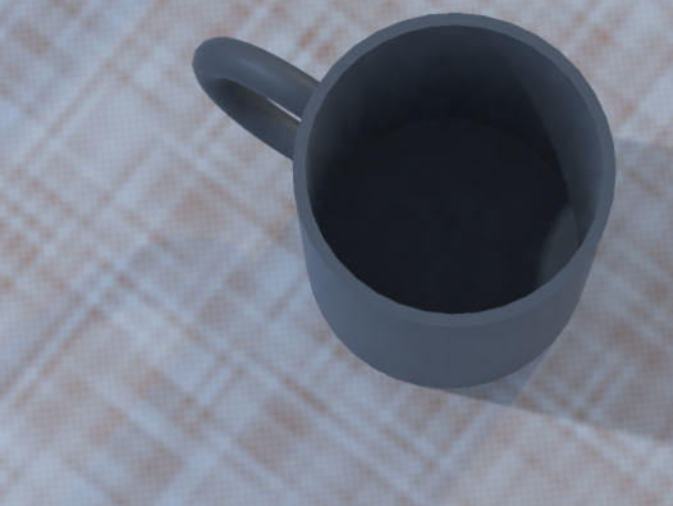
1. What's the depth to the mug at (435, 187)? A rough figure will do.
67 centimeters
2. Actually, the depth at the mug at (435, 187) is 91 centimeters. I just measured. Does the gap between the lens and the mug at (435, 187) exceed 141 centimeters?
no
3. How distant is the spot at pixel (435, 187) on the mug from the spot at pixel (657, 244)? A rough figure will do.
8 centimeters
